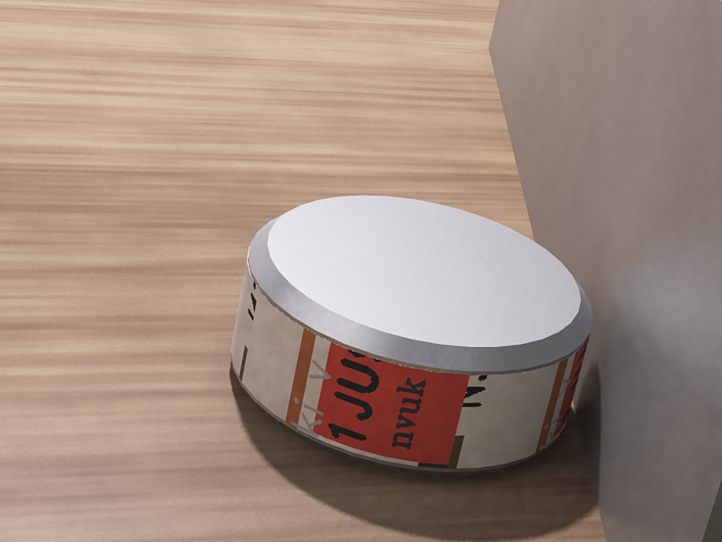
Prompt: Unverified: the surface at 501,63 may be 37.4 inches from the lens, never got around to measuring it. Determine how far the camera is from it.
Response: About 27.7 inches.

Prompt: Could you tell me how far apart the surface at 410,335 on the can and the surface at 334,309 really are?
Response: roughly 0.7 inches

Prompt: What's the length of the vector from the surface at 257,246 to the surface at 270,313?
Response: Approximately 1 inch.

